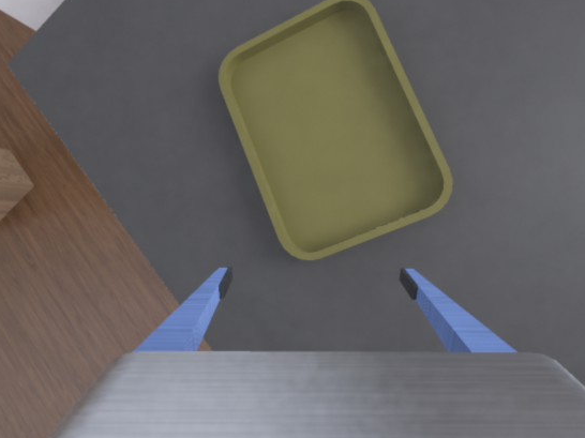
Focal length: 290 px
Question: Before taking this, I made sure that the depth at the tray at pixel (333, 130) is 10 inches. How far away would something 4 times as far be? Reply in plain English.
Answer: It works out to 40 inches.

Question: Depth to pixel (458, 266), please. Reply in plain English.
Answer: It's 9.2 inches away.

